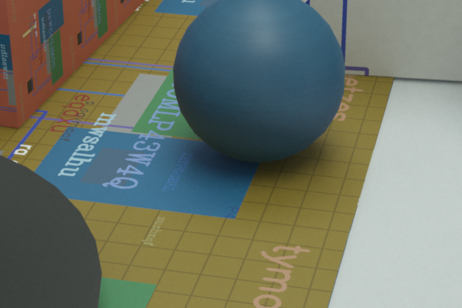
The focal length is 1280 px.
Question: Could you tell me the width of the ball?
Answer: That'd be about 6.5 cm.

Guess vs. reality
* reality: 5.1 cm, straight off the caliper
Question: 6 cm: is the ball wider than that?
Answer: no

